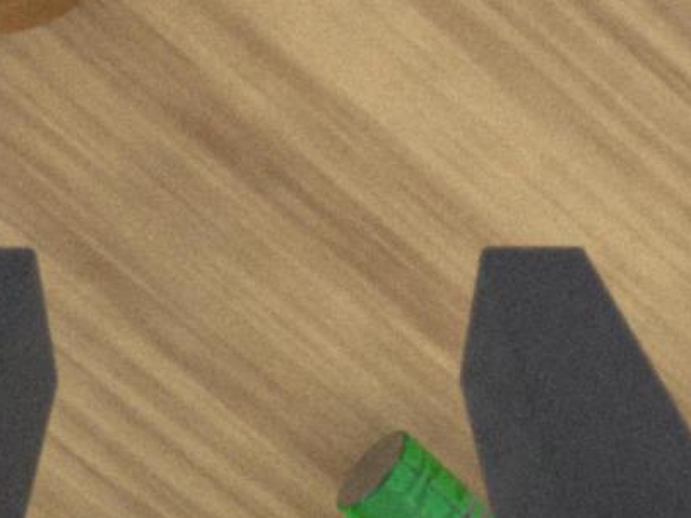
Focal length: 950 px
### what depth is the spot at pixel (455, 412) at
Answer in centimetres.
Depth: 13.9 centimeters.

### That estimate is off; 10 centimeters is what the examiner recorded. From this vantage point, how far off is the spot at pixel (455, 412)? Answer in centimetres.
10 centimeters, as you mentioned.

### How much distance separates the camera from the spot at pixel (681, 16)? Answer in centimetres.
That's 9.5 centimeters.

